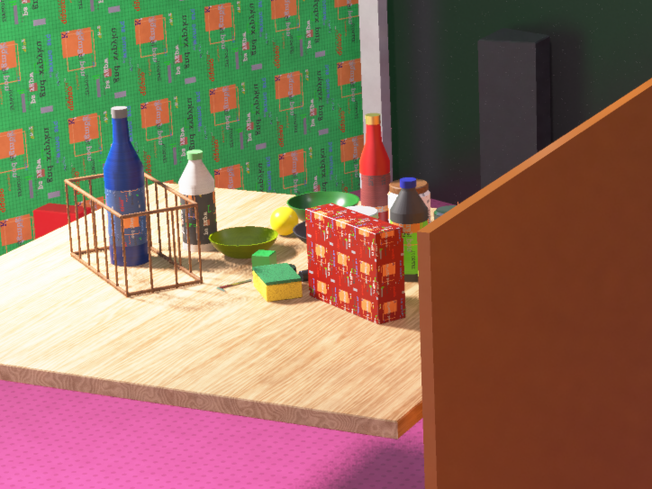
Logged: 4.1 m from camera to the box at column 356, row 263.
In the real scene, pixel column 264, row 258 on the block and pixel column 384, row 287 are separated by 0.4 m, point to point.
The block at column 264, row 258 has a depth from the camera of 4.4 m.
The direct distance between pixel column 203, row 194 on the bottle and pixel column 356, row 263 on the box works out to 0.6 m.
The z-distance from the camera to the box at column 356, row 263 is 4.1 m.
